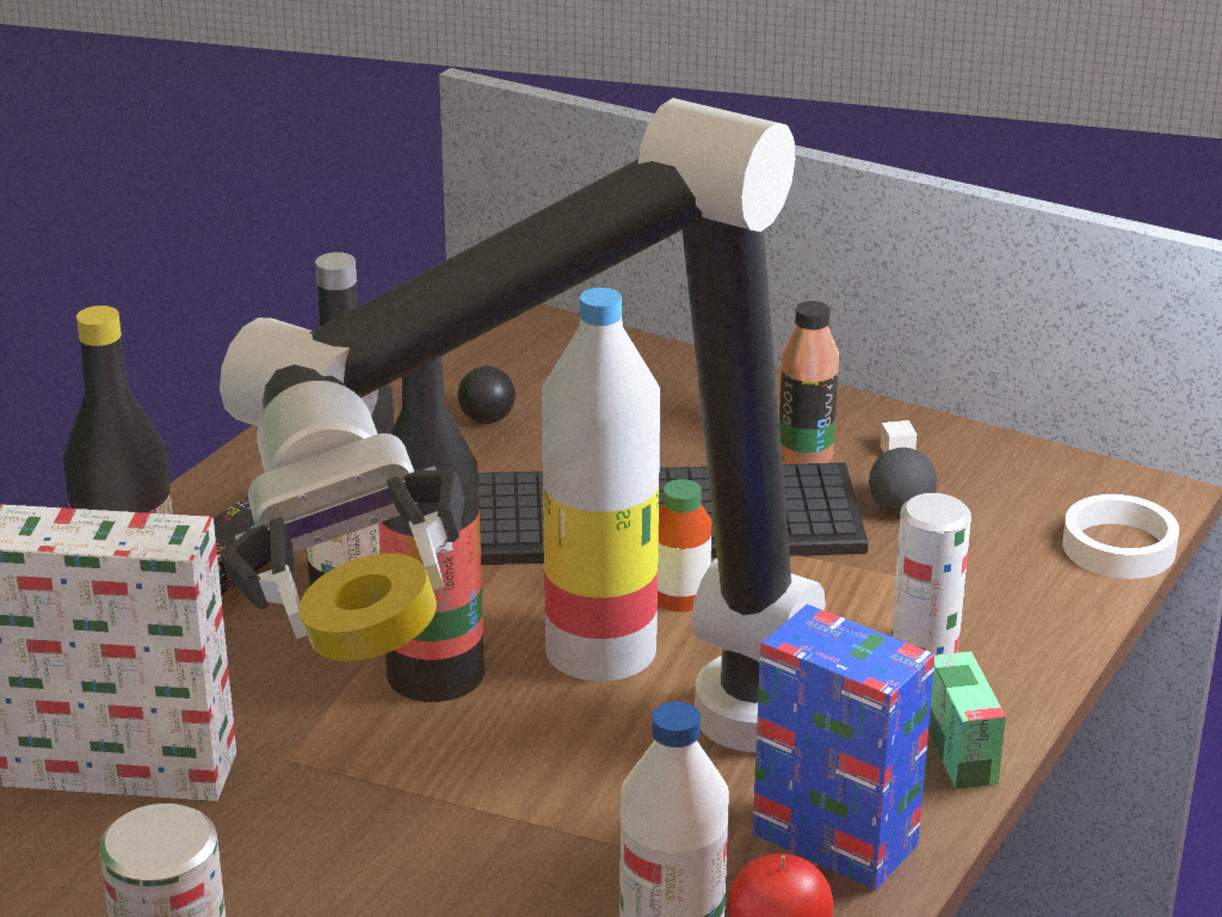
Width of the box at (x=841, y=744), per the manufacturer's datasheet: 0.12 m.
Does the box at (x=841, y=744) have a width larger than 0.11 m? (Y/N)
Y.
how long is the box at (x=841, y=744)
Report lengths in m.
Approximately 0.18 m.
